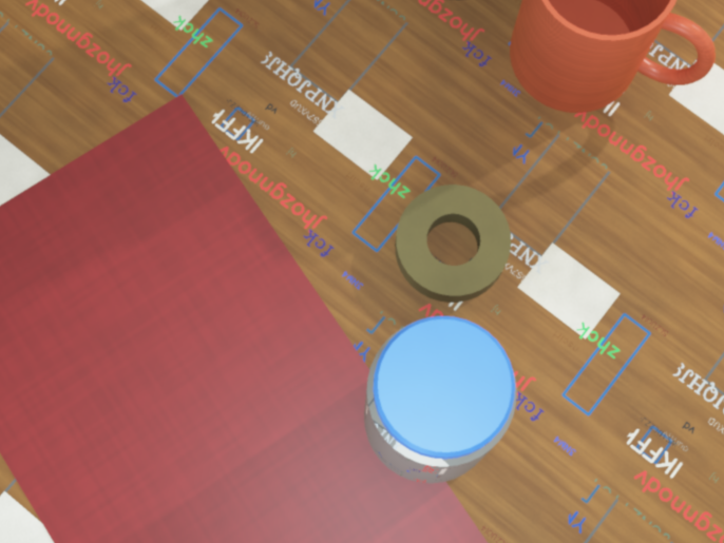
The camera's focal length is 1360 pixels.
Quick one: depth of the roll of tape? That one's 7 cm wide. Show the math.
Actual span = 7.0 cm (given)
Opposite edges: (395, 243), (510, 243)
Span in the image = 510 - 395 = 115 px
Depth = focal length * actual span / span in the image = 1360 * 7.0 / 115 = 82.8 cm
